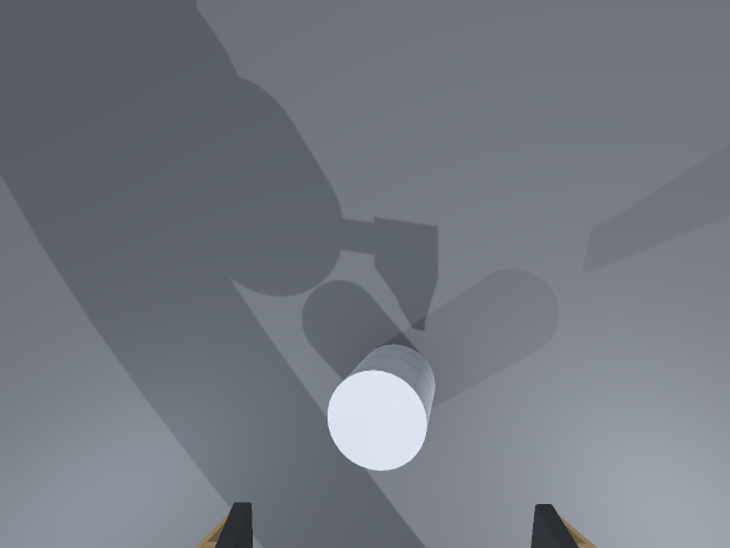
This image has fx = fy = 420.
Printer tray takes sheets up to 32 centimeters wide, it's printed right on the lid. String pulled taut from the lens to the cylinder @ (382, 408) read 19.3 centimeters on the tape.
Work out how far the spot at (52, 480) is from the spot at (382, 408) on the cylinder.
The segment joining the spot at (382, 408) on the cylinder and the spot at (52, 480) has a length of 28.4 centimeters.
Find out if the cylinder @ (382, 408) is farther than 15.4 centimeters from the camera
yep
